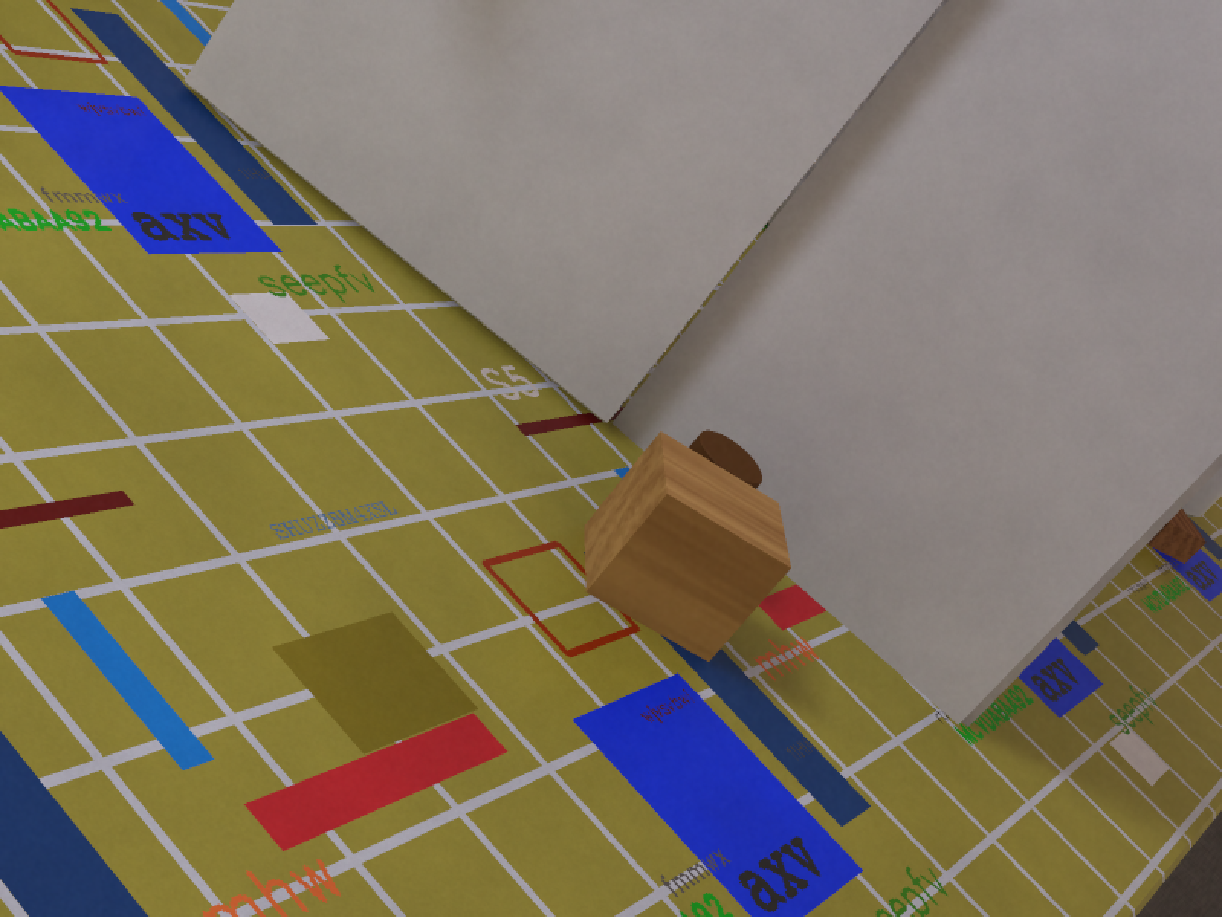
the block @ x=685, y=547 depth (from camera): 581 mm.
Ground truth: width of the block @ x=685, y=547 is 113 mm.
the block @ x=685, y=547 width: 113 mm.
